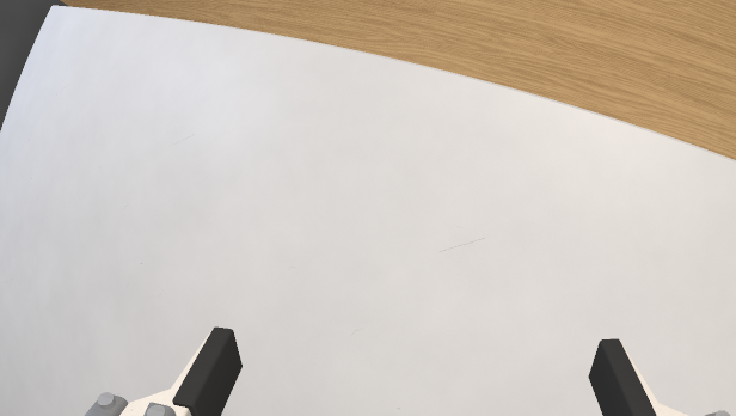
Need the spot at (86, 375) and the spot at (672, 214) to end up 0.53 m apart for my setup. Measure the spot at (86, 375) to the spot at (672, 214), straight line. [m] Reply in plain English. Looks like 0.465 m.
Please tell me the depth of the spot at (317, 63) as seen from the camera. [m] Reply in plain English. Close to 0.3 m.
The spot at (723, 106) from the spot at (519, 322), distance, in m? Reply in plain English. 0.962 m or so.
